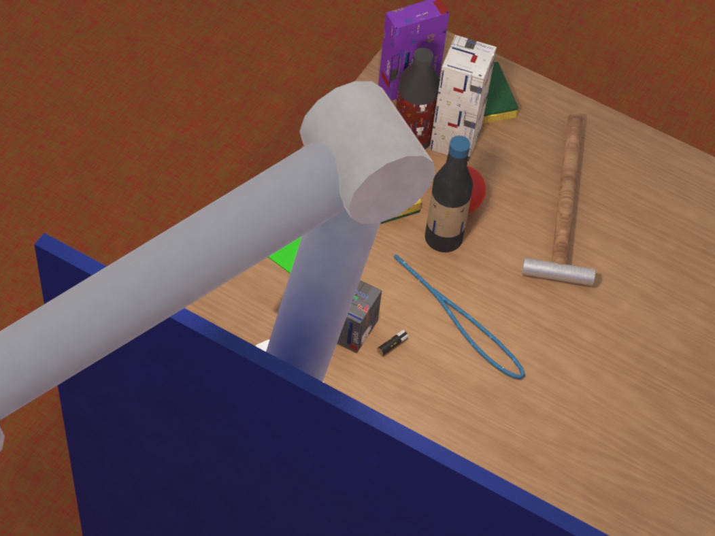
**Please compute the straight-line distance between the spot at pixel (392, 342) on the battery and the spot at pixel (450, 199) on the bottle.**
roughly 0.23m

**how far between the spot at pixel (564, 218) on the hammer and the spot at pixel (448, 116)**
Just about 0.24m.

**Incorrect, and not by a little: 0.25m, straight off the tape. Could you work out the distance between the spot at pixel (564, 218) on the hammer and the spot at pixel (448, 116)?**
0.25m, going by the figure you gave.

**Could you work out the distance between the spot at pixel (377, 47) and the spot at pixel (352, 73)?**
0.1m

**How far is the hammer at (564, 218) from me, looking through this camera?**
2.73m.

